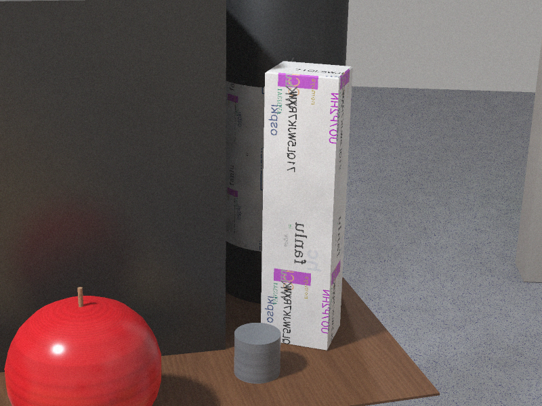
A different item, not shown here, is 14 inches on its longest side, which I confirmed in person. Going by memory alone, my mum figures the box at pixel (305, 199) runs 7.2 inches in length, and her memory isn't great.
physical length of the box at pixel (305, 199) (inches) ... 7.1
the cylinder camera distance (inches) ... 21.1
